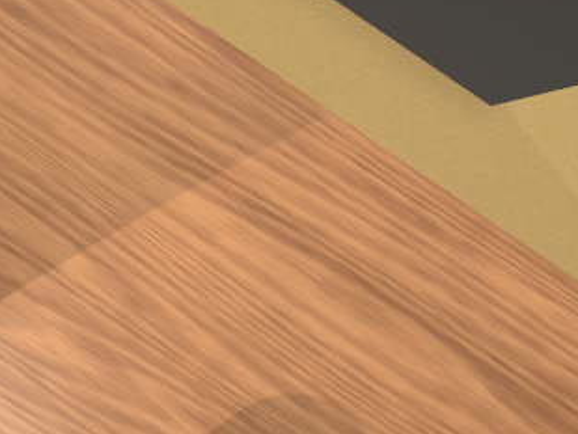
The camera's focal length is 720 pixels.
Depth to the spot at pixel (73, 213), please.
12.8 in
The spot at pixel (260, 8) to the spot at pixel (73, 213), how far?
33.5 in
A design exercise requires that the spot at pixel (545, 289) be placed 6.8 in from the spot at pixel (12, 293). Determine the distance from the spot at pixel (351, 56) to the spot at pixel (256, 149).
32.9 in
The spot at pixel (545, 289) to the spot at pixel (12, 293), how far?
9.7 in
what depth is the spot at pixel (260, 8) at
43.9 in
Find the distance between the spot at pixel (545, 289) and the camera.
13.8 in
